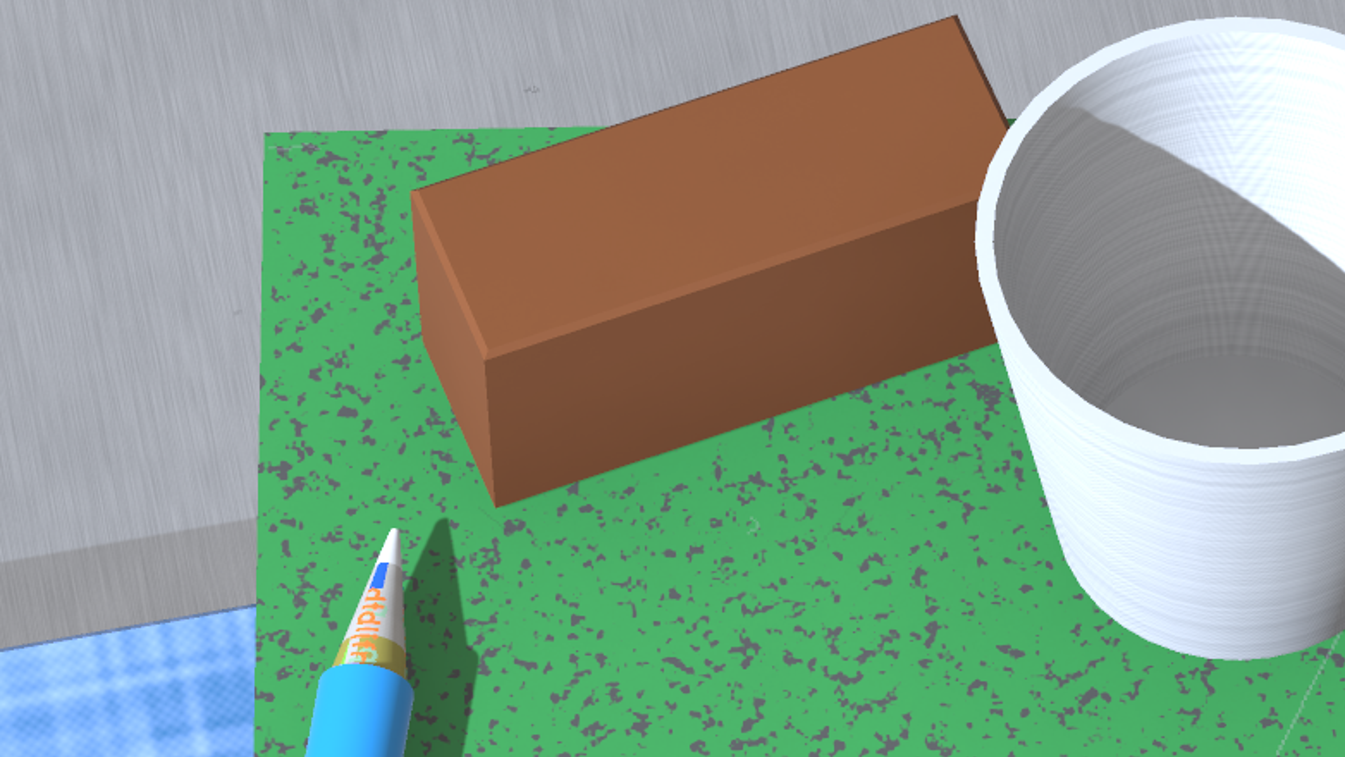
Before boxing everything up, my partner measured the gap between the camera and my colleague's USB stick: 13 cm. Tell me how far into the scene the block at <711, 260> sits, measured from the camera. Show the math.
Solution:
Actual span ≈ 5.9 cm
Edges: (674, 105), (775, 415)
Span in pixels = sqrt((775 - 674)^2 + (415 - 105)^2) = 326 px
Focal length ≈ 11160 px
Depth = focal length * actual span / span in pixels = 11160 * 5.9 / 326 = 202.0 cm
